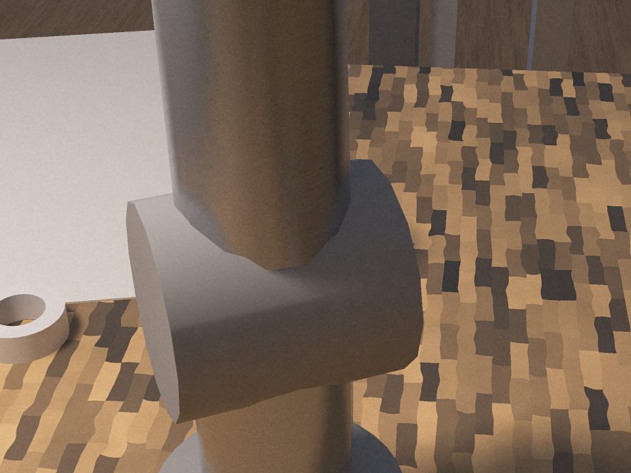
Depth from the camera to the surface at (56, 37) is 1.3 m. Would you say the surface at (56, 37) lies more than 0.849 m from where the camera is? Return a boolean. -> true
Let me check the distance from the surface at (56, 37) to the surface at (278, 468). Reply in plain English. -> It comes to 0.845 m.
